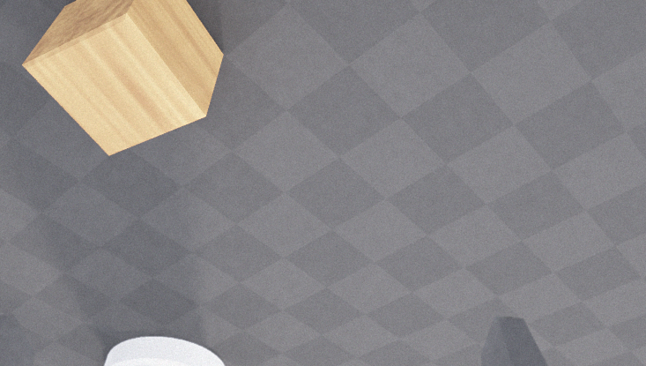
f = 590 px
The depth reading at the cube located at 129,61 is 21.2 cm.
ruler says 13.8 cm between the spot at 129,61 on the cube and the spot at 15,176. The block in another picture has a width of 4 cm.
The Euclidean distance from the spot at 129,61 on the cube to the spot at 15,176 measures 13.8 cm.
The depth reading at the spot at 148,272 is 34.4 cm.
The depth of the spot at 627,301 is 35.2 cm.
